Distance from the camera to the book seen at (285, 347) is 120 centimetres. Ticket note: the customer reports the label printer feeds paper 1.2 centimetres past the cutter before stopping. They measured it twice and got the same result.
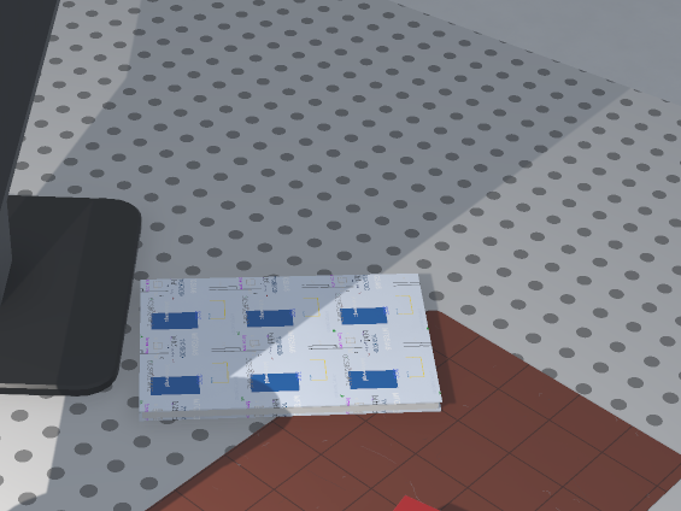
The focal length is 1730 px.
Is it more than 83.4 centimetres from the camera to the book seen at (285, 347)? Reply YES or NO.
YES

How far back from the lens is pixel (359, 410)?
116.4 centimetres from the camera.

